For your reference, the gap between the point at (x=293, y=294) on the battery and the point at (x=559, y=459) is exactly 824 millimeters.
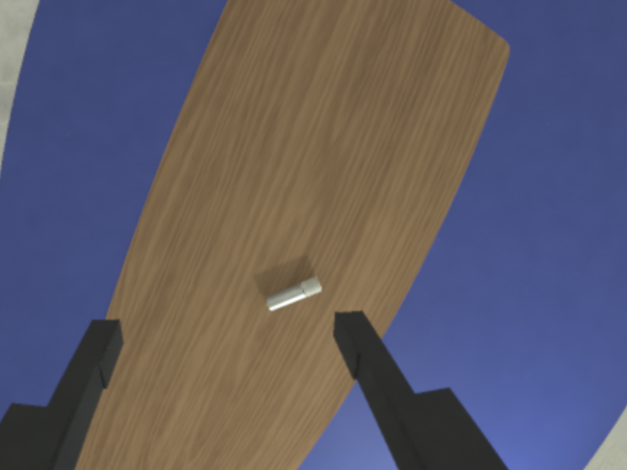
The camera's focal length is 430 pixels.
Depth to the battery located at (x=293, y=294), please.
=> 443 millimeters.
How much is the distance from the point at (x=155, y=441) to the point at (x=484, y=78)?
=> Straight line: 592 millimeters.
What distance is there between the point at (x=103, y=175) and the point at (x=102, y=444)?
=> I get 353 millimeters.
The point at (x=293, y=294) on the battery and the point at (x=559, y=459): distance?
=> It comes to 824 millimeters.
